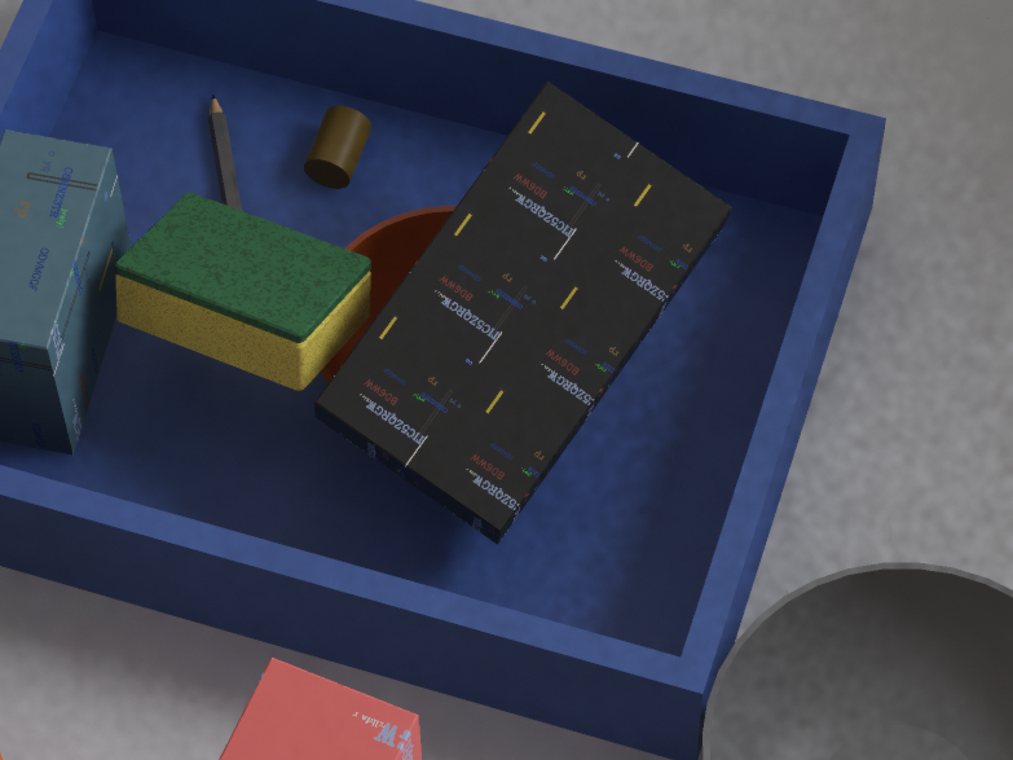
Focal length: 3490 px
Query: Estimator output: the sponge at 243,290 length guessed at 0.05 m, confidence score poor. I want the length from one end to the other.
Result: about 0.11 m
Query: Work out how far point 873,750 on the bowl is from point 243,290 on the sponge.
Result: about 0.34 m
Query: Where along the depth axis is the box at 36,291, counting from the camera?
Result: about 1.52 m
